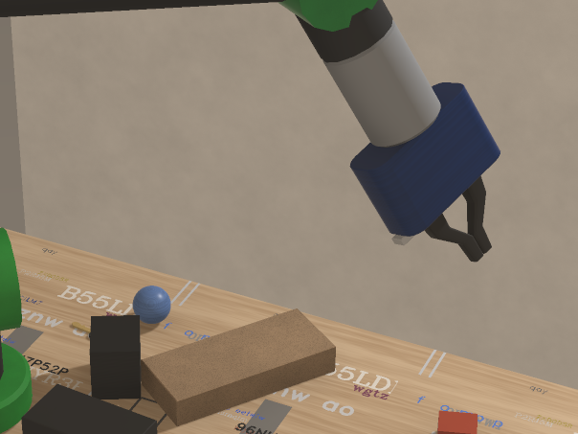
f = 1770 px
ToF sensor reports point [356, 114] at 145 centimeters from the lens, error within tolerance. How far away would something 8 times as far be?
1160 centimeters.

